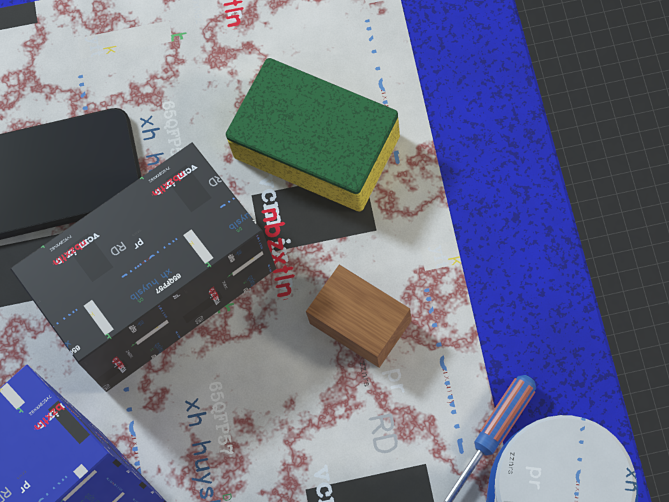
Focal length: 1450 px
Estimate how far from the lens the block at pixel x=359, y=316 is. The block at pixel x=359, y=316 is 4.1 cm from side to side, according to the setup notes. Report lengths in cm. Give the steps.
True span = 4.1 cm (as stated)
Opposite edges: (320, 290), (397, 340)
Apparent span = √((397 − 320)² + (340 − 290)²) = 92 px
Depth = focal length × true span ÷ apparent span = 1450 × 4.1 ÷ 92 = 64.6 cm
